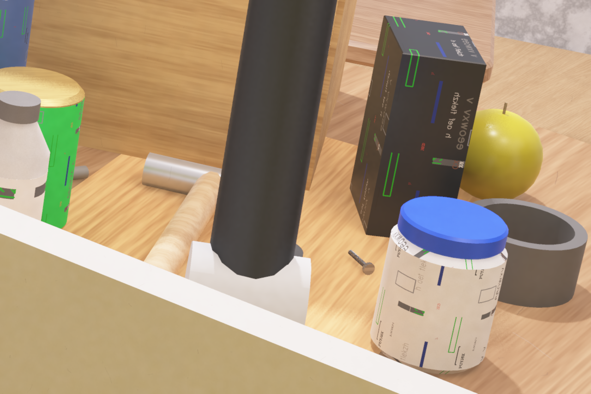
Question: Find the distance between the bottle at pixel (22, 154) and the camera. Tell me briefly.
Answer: Approximately 142cm.

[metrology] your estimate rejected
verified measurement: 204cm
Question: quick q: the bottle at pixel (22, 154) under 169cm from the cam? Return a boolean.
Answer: false

